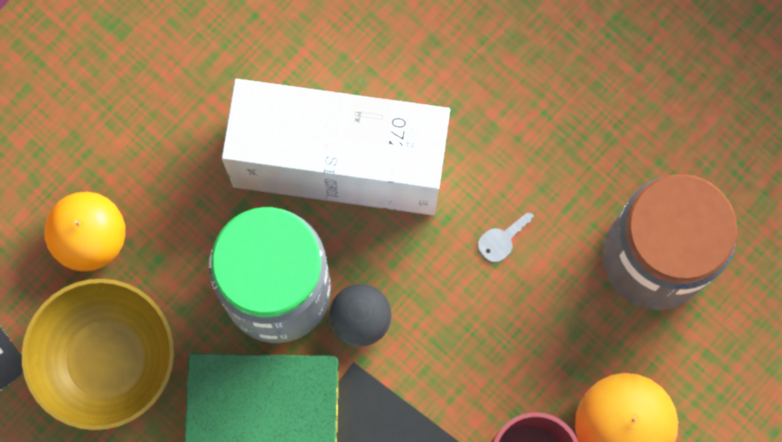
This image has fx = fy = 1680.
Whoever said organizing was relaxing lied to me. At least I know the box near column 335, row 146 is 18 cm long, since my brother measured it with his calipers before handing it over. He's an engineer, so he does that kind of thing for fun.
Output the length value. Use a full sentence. Along its longest axis, the box near column 335, row 146 measures 18 cm.
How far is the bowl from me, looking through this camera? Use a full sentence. The distance from the camera to the bowl is 146 cm.
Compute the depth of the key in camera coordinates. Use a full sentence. The key sits 148.3 cm from the camera.
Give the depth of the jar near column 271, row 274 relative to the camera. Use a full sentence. Along the camera's viewing axis, the jar near column 271, row 274 is 132.5 cm out.
